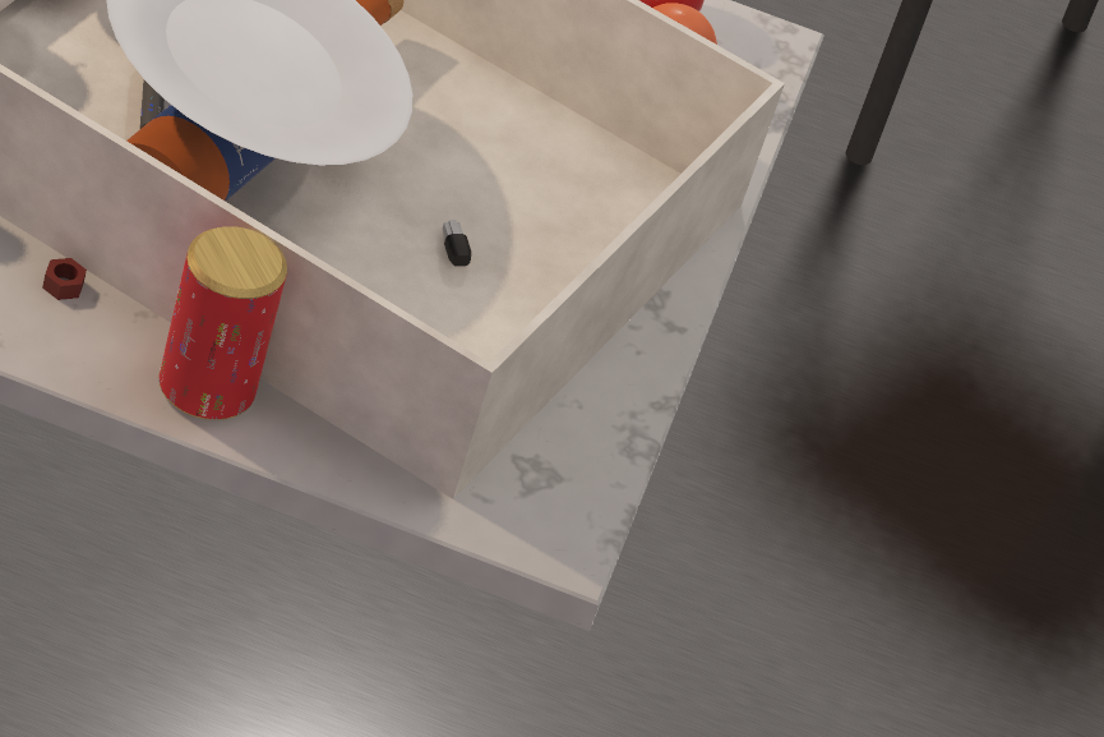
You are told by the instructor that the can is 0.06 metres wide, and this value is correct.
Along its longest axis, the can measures 0.12 metres.
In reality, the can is 0.06 metres wide.
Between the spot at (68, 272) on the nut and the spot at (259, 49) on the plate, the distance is 0.2 metres.
